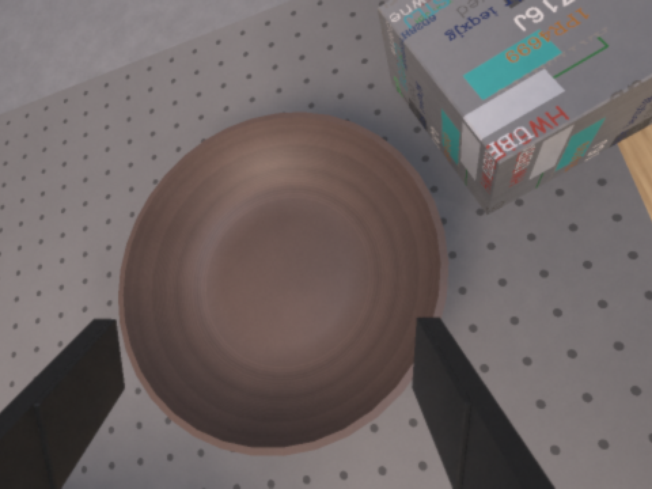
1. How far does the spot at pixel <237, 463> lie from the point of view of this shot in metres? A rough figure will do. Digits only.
0.21
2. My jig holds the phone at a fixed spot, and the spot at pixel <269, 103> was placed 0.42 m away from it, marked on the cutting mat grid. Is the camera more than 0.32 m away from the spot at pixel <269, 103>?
yes
